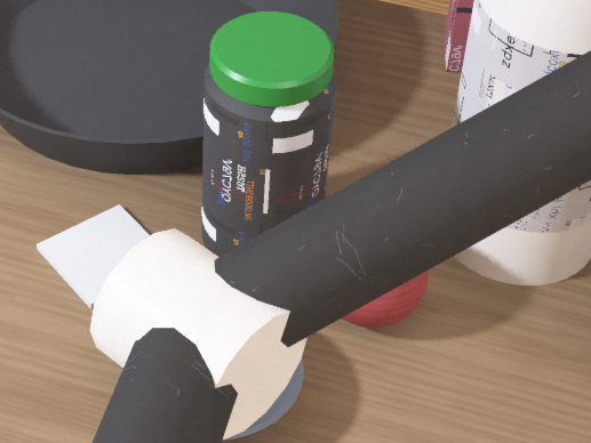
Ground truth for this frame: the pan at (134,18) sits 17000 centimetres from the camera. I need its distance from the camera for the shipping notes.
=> It looks closer to 89.8 centimetres, so I'd double-check that 17000 centimetres.
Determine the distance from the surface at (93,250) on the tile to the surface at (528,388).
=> approximately 23.7 centimetres
